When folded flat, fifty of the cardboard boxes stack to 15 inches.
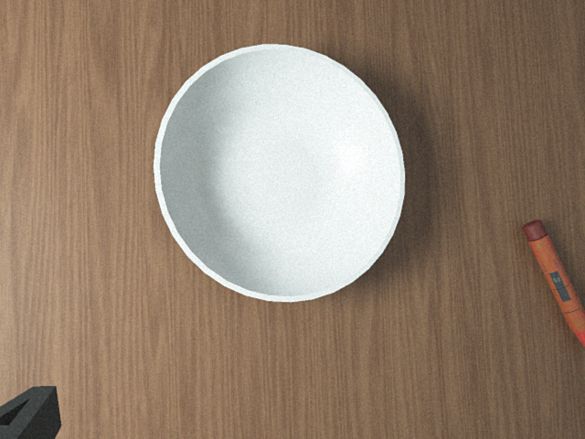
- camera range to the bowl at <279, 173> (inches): 13.7
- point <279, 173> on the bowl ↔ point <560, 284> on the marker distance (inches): 8.5
